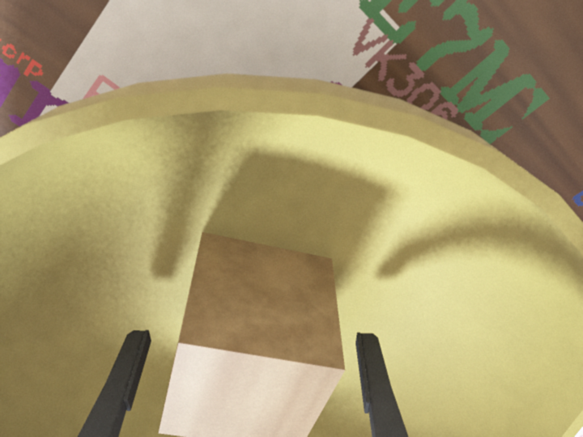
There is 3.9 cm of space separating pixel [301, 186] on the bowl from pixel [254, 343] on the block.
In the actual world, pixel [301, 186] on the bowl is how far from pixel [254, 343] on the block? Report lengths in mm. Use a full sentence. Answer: The 3D distance between pixel [301, 186] on the bowl and pixel [254, 343] on the block comes to 39 millimeters.
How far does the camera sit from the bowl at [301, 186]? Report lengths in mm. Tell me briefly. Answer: The depth of the bowl at [301, 186] is 118 millimeters.
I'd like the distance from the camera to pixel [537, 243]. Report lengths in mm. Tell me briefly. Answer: The camera is separated from pixel [537, 243] by 98 millimeters.
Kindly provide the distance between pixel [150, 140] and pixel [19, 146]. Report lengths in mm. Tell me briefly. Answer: Straight-line distance, pixel [150, 140] to pixel [19, 146]: 34 millimeters.
